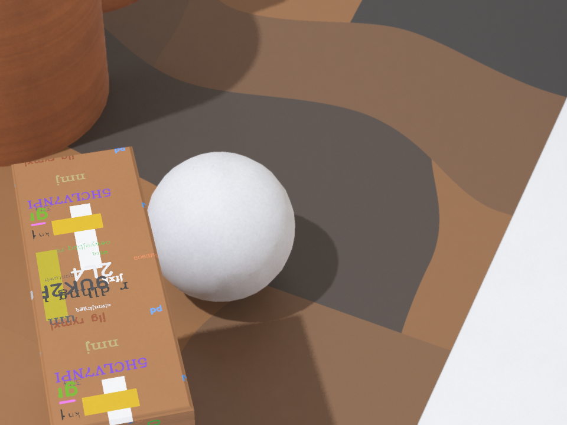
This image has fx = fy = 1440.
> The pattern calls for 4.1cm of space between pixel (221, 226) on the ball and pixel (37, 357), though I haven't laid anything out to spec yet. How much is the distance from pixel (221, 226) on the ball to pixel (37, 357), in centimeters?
Approximately 6.6cm.
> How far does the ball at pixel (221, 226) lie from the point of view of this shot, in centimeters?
Around 38.9cm.
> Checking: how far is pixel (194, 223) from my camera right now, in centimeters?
Around 39cm.
